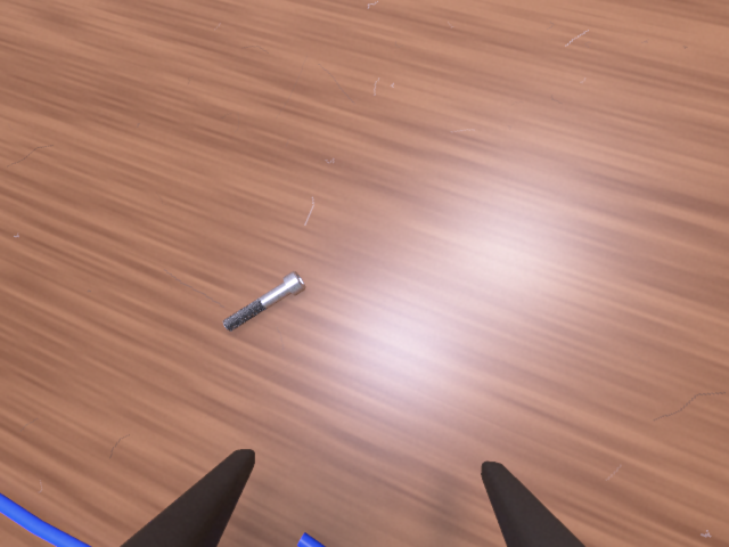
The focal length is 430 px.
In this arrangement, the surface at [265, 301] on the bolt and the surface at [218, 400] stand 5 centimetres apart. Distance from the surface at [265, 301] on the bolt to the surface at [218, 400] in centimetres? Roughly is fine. 5 centimetres
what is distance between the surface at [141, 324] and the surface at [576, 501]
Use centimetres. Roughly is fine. 20 centimetres
